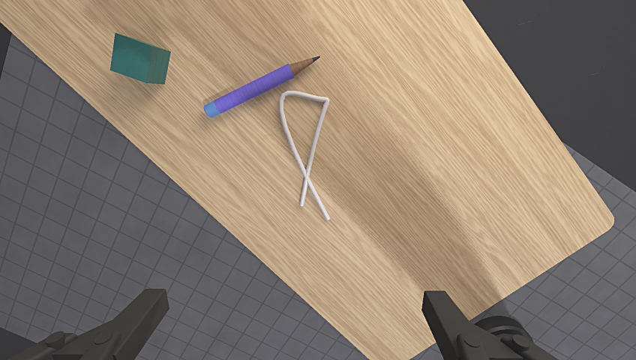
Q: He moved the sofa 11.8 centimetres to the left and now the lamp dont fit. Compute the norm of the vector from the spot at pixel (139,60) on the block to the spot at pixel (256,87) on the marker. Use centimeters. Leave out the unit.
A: 11.7
